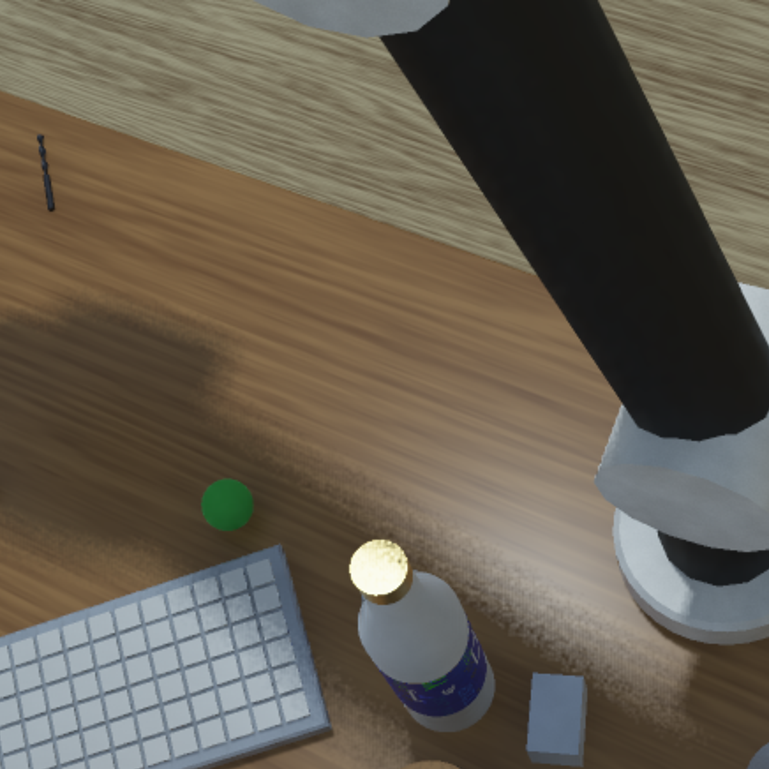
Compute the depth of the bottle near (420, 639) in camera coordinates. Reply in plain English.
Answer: Along the camera's viewing axis, the bottle near (420, 639) is 90.7 cm out.
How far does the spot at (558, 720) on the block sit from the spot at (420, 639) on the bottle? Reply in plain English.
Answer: The 3D distance between the spot at (420, 639) on the bottle and the spot at (558, 720) on the block comes to 14.5 cm.
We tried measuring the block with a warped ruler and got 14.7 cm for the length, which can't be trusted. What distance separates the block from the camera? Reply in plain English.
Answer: The block is at a depth of 100.1 cm.
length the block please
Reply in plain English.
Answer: The longest visible dimension of the block is 5.2 cm.
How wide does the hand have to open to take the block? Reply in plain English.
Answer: Measured across, the block comes to 3.2 cm.
